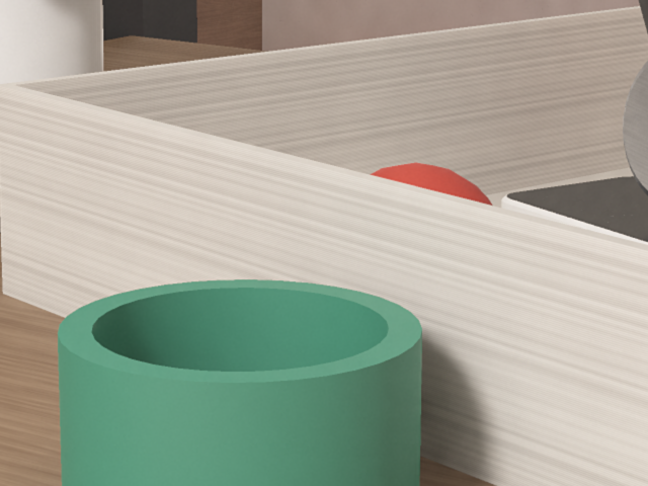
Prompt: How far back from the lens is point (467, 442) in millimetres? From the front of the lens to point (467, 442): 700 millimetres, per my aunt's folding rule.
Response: 700

